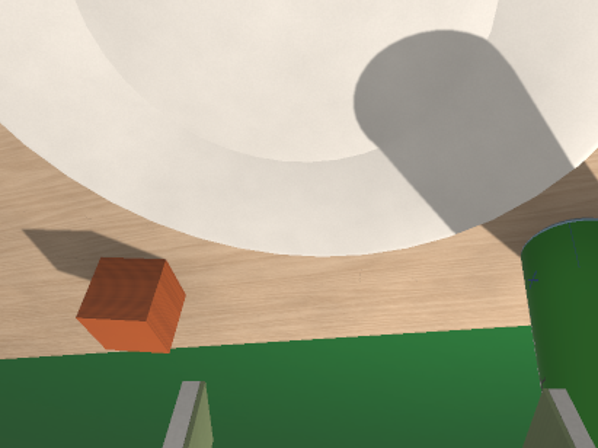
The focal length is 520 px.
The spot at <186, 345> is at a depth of 42.4 centimetres.
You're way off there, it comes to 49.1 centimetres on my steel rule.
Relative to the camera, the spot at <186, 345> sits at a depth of 49.1 centimetres.
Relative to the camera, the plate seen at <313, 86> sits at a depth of 23.6 centimetres.
